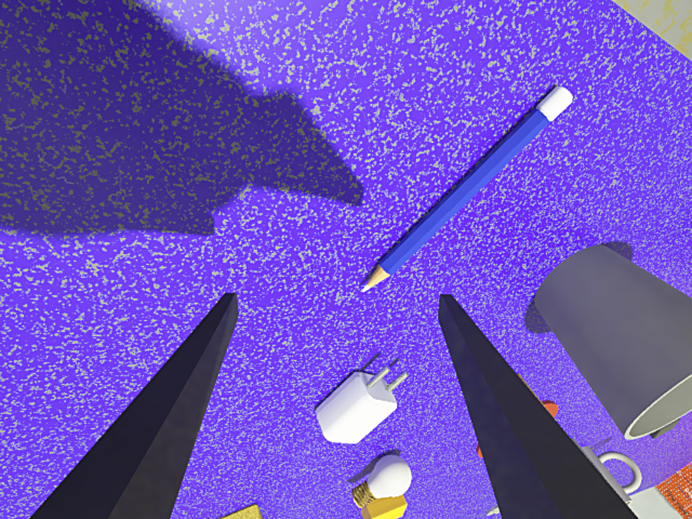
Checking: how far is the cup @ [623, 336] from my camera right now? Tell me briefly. About 24.6 cm from the camera.
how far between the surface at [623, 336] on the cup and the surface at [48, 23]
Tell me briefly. Roughly 27.8 cm.
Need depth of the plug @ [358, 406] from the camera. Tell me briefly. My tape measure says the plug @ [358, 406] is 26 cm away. 26 cm.
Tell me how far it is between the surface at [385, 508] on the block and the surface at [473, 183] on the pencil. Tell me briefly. It comes to 35 cm.
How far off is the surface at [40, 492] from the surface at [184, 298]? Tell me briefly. Straight line: 14.4 cm.
